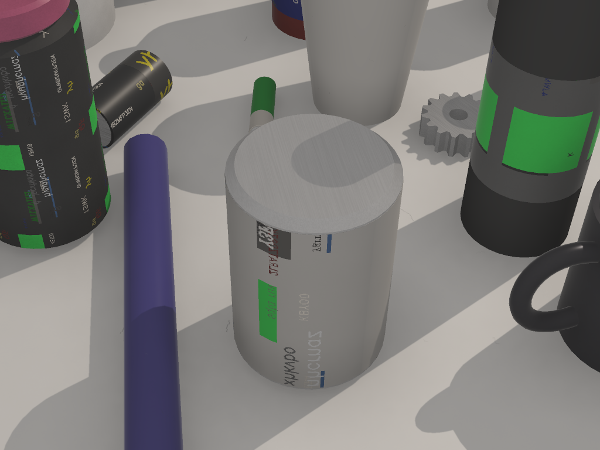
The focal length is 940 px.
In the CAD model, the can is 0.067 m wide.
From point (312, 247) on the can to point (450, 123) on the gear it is 0.209 m.
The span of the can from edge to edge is 0.067 m.
